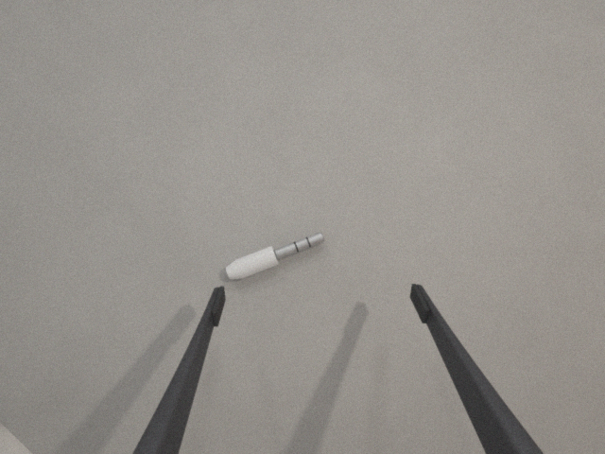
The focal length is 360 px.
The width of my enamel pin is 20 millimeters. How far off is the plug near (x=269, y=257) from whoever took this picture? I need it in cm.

19.9

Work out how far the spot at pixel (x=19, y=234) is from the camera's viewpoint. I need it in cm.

20.9

